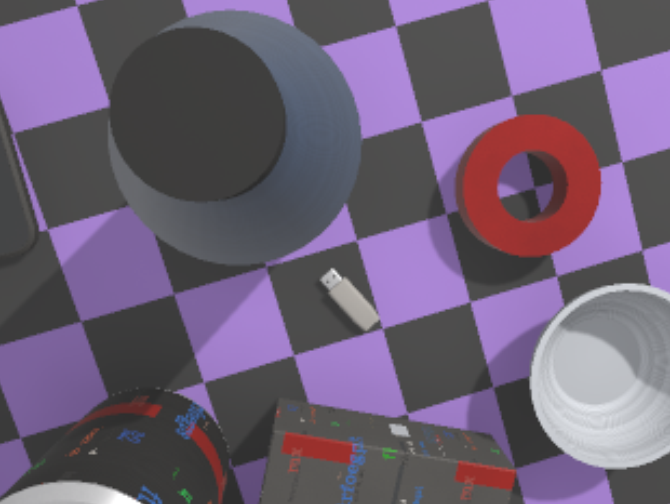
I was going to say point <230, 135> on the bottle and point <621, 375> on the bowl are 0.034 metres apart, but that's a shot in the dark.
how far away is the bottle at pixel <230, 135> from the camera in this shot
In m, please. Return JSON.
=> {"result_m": 0.121}
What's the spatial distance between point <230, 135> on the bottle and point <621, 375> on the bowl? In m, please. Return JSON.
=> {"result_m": 0.266}
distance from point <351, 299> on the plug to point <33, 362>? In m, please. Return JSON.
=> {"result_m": 0.148}
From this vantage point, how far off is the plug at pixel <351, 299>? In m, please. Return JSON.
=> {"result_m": 0.31}
